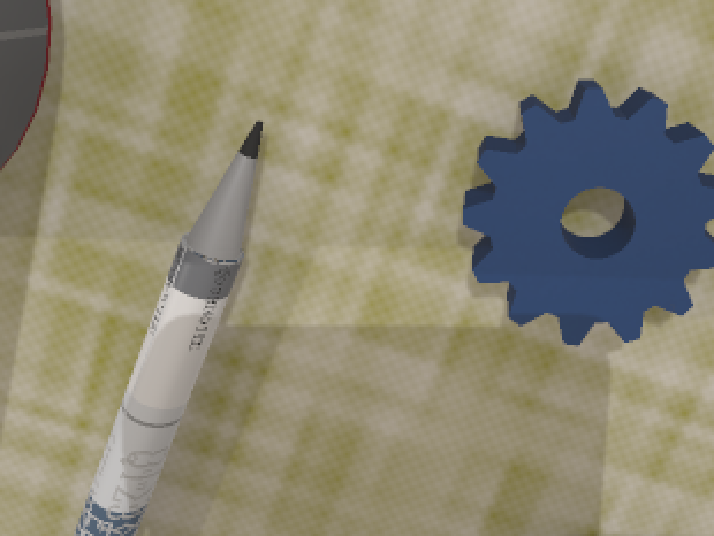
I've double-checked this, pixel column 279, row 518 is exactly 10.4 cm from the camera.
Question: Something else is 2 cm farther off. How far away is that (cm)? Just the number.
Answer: 12.4

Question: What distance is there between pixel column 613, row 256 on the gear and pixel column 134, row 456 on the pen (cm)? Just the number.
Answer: 5.7

